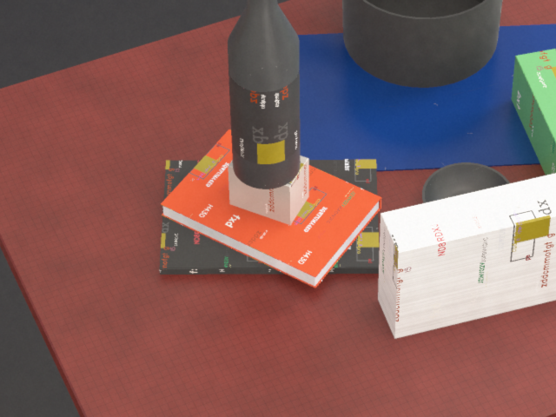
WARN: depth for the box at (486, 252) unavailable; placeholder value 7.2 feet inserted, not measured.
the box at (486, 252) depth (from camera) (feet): 7.4
